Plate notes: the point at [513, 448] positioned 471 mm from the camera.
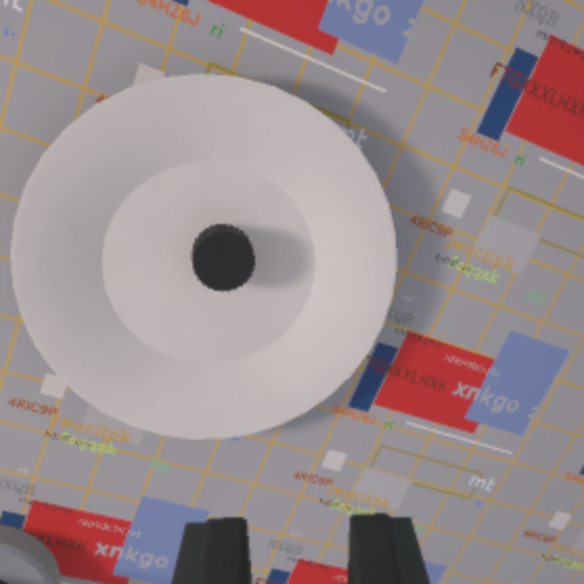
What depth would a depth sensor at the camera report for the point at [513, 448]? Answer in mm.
471
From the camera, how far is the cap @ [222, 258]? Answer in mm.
377
